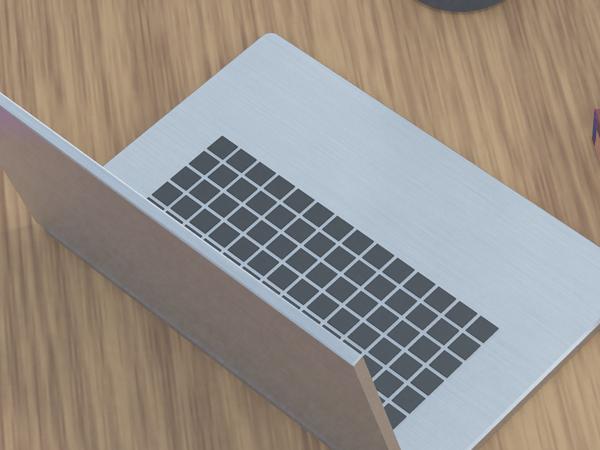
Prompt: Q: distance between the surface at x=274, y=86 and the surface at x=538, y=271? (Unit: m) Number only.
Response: 0.26

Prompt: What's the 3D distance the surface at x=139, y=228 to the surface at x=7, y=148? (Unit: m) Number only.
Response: 0.15

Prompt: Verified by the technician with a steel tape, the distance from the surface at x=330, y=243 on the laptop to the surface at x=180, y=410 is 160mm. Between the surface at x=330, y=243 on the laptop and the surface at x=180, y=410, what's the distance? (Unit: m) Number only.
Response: 0.16

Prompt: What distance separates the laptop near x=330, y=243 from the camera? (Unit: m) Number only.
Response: 1.58

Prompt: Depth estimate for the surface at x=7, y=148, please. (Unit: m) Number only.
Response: 1.48

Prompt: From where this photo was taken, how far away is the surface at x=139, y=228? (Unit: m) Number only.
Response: 1.38

